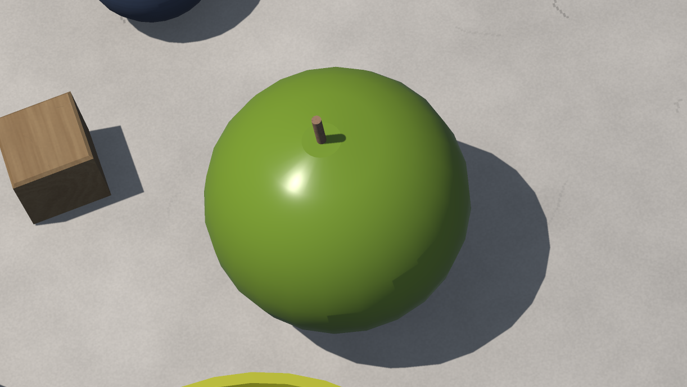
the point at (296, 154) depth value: 48 cm
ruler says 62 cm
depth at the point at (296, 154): 62 cm
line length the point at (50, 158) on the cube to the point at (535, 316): 19 cm
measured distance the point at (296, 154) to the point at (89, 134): 13 cm
